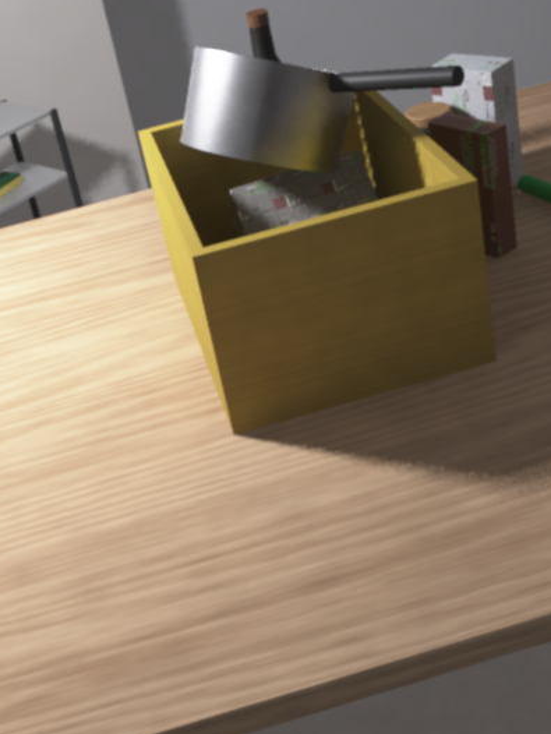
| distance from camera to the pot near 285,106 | 50.8 inches. |
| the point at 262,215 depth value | 56.1 inches. |
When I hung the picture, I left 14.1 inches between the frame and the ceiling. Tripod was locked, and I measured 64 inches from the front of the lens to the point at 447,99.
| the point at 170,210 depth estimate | 50.4 inches. |
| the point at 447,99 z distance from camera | 64 inches. |
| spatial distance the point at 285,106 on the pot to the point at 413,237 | 9.1 inches. |
